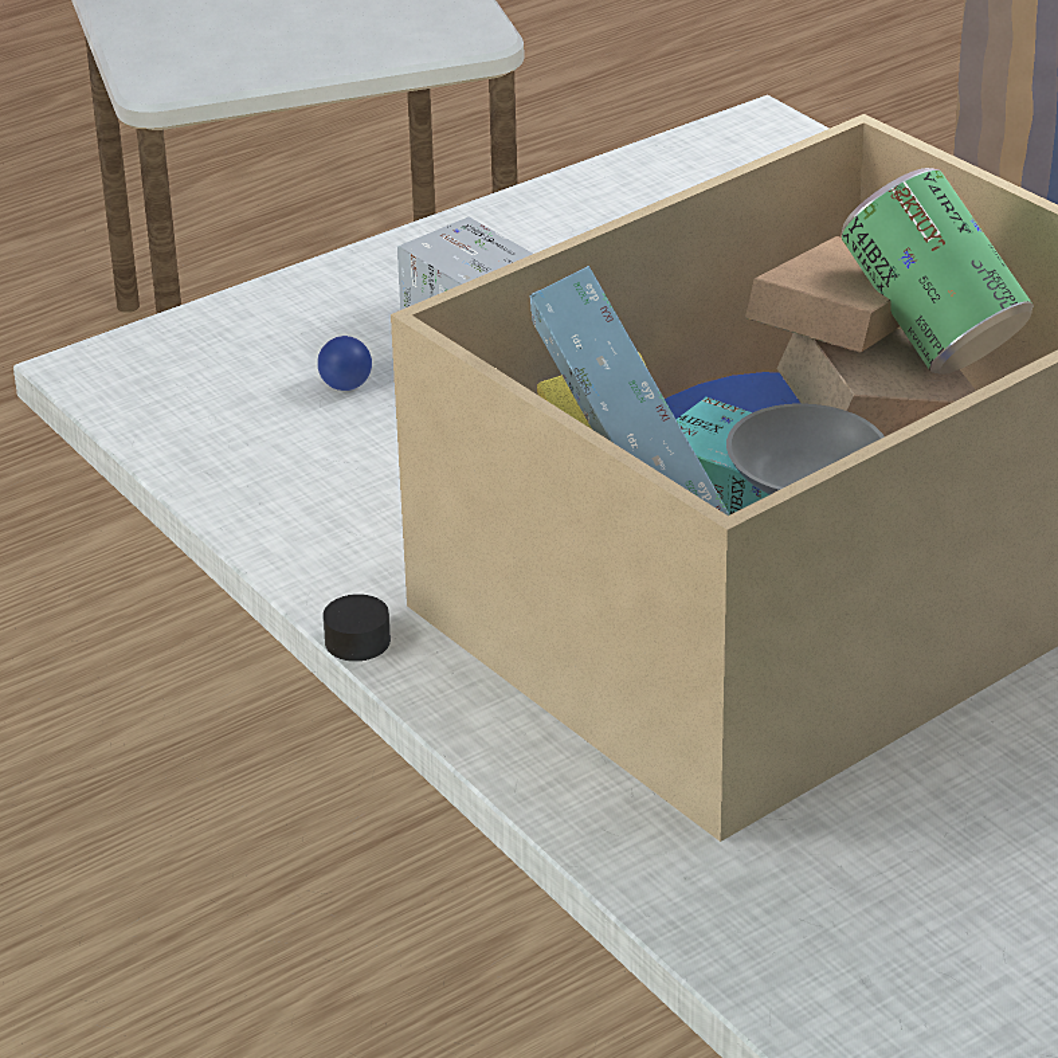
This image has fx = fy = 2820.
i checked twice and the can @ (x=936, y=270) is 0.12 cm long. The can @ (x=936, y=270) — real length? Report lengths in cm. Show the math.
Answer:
0.12 cm can't be right, so I'll go by the picture.
Depth ~ 172.7 cm
Edges: (879, 189), (990, 350)
Apparent size = sqrt((990 - 879)**2 + (350 - 189)**2) = 196 px
Actual size = depth * apparent size / focal length = 172.7 * 196 / 2820 = 12.0 cm
